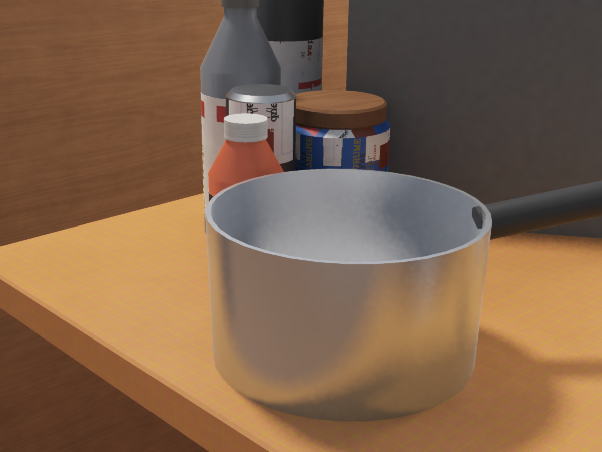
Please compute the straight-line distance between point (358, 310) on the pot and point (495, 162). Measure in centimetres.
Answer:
33.7cm
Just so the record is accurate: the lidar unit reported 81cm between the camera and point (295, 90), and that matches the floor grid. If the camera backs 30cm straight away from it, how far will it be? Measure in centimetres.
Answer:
111cm
